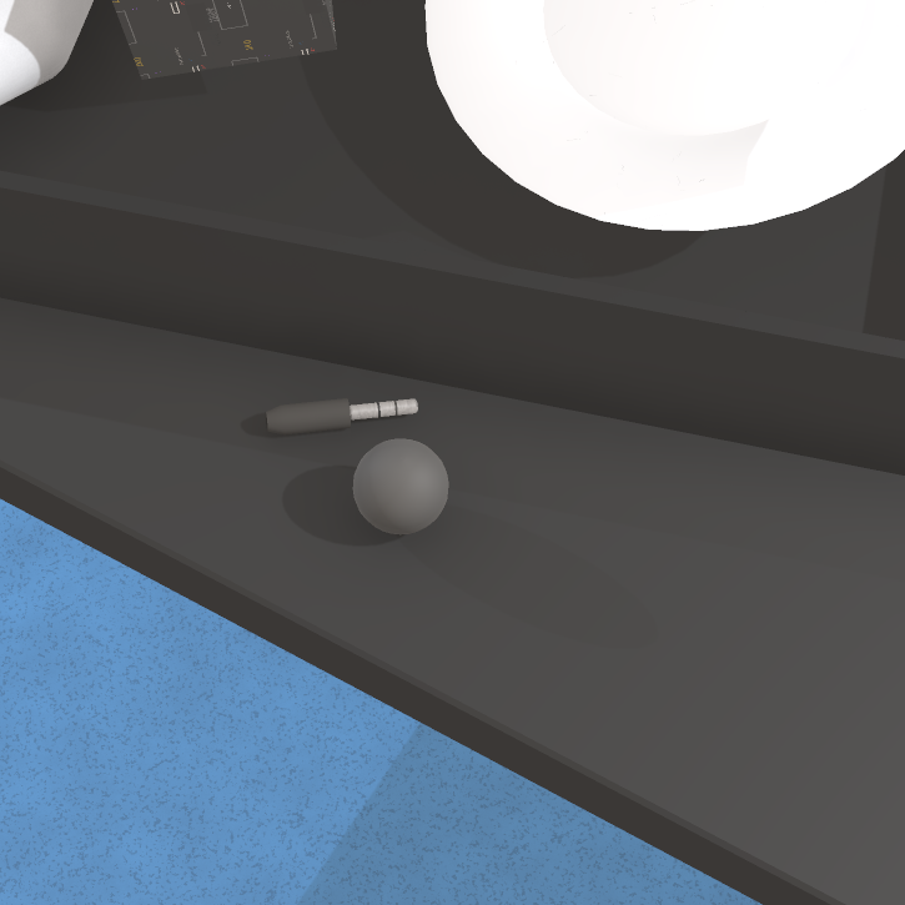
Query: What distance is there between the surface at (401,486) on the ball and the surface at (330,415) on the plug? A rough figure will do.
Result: About 0.07 metres.
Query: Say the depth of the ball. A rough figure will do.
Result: 0.97 metres from the camera.
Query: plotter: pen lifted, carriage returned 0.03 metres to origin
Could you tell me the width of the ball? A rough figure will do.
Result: Just about 0.04 metres.
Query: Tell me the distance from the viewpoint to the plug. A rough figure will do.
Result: About 1.02 metres.
